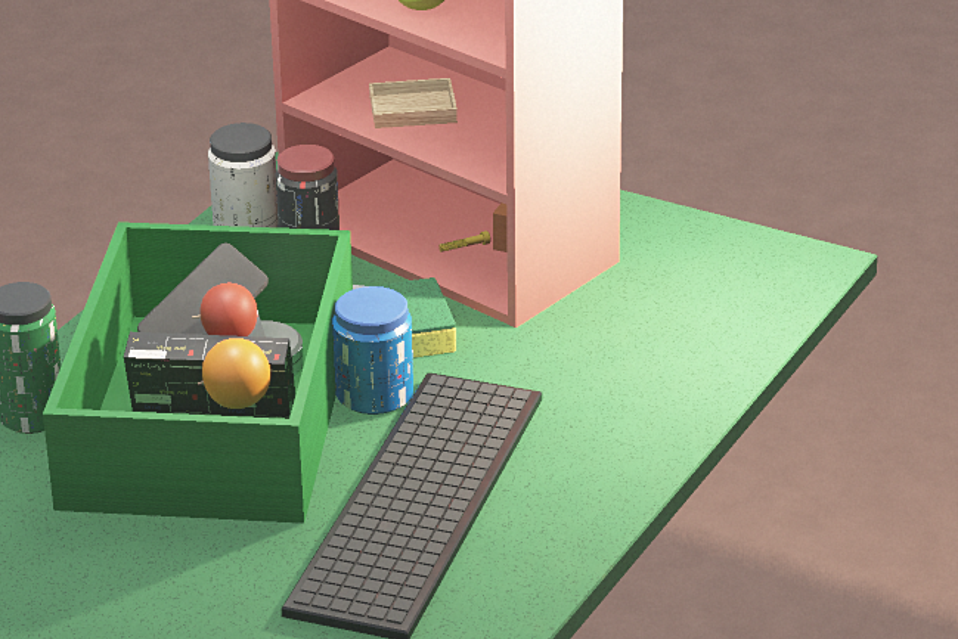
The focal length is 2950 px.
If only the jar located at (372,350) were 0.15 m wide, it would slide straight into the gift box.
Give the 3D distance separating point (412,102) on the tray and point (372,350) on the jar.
Around 0.4 m.
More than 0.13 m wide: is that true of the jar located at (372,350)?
Nope.
